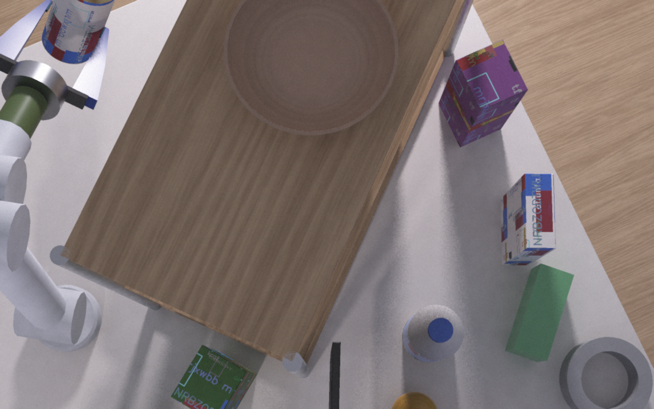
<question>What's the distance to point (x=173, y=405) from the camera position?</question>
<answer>It's about 56.7 in away.</answer>
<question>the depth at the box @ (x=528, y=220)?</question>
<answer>Maybe 51.3 in.</answer>
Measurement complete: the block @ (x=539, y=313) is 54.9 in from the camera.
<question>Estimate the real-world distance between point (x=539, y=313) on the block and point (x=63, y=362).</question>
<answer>25.5 in</answer>
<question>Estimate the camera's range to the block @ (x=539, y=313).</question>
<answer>54.9 in from the camera.</answer>
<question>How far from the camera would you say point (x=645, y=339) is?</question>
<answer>The camera is 93.7 in from point (x=645, y=339).</answer>
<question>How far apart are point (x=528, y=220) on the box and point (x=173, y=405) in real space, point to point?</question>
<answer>It comes to 21.3 in.</answer>
